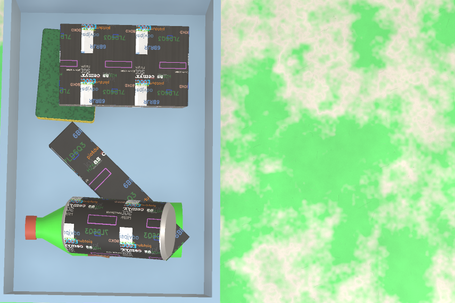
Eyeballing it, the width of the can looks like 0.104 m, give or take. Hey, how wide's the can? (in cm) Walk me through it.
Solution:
Depth: about 119.8 cm
Opposite edges: (116, 256), (120, 199)
Apparent size = sqrt((120 - 116)^2 + (256 - 199)^2) = 57 px
Focal length: about 1050 px
True size = depth * apparent size / focal length = 119.8 * 57 / 1050 = 6.5 cm
